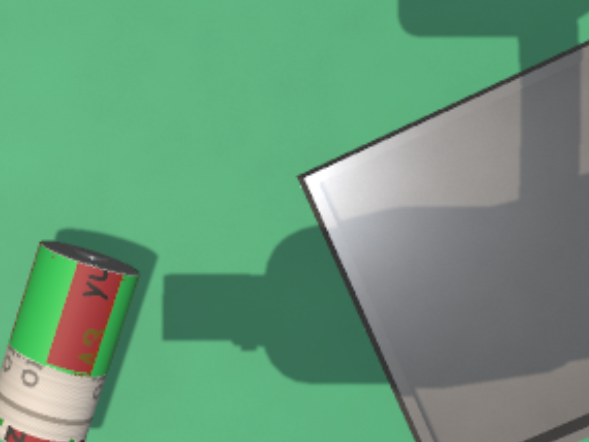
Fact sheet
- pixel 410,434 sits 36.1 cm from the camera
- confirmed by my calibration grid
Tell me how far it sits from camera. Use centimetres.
36.1 cm
